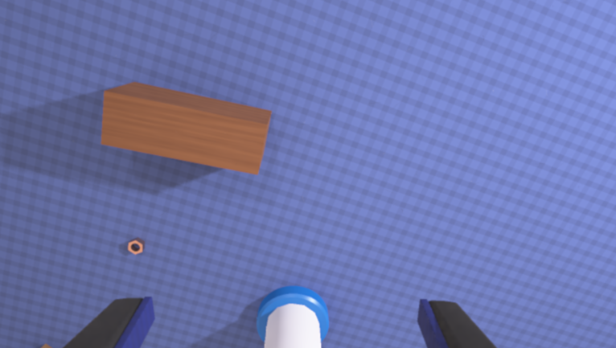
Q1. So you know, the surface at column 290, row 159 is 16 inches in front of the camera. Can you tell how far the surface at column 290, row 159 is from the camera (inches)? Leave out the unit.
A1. 16

